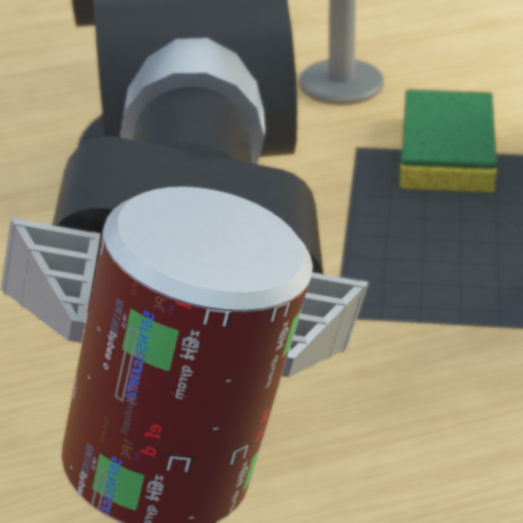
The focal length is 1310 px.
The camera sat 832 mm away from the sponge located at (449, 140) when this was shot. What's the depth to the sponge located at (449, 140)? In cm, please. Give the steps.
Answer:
Distance = 83.2 cm (your figure)
There's nothing to calculate: the depth is 83.2 cm.
